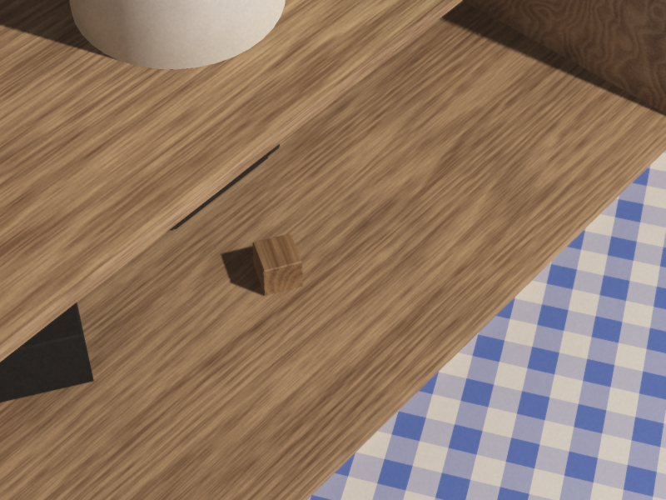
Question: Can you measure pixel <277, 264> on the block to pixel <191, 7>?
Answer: Estimated: 9.1 inches.

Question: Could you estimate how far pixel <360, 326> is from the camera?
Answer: Maybe 23.7 inches.

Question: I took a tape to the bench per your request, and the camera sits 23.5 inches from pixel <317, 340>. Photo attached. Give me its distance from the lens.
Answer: The stated value is 23.5 inches.

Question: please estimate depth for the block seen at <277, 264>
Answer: Depth: 23.7 inches.

